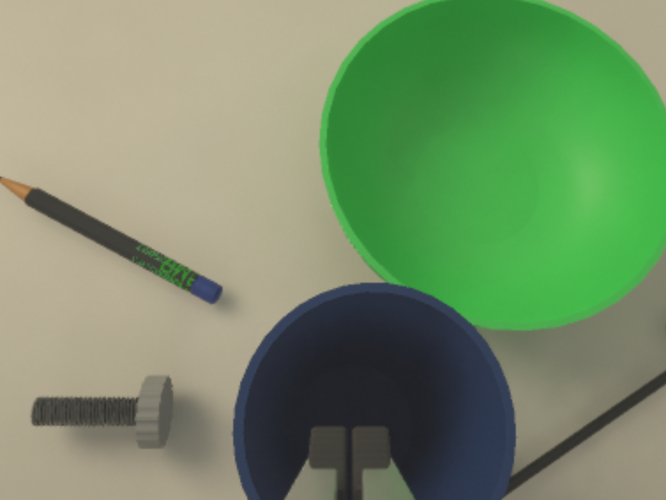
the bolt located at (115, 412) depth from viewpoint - 11.1 inches
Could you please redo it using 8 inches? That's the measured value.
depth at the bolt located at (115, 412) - 8 inches
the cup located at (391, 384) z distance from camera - 8.6 inches
